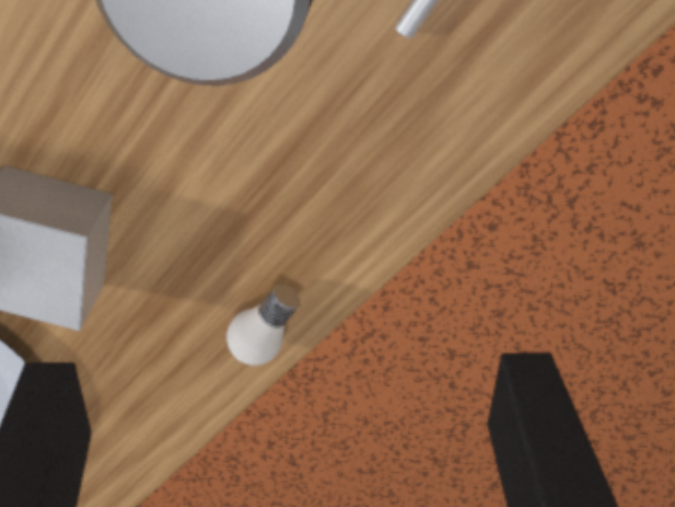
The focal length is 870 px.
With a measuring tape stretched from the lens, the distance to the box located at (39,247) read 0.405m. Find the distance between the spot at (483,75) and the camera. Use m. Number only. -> 0.37
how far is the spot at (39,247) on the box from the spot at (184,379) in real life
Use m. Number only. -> 0.134
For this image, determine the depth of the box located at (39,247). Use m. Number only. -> 0.405
